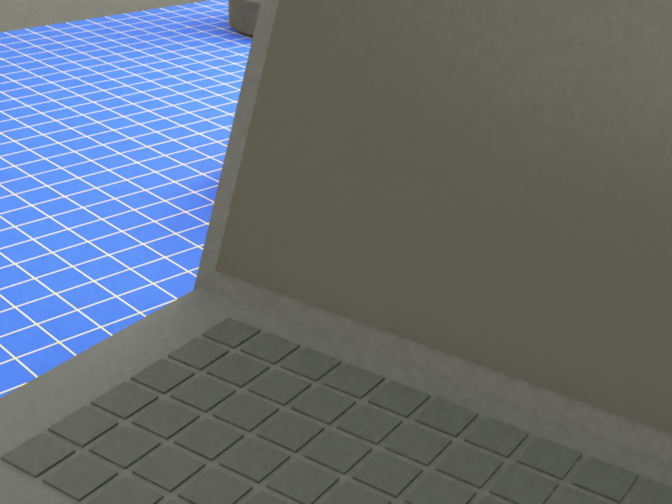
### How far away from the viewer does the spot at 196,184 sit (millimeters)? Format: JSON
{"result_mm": 568}

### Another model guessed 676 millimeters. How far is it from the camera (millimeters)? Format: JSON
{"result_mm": 568}

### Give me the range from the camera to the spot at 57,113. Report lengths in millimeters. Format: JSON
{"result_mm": 670}

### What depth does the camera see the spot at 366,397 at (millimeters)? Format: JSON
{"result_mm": 364}

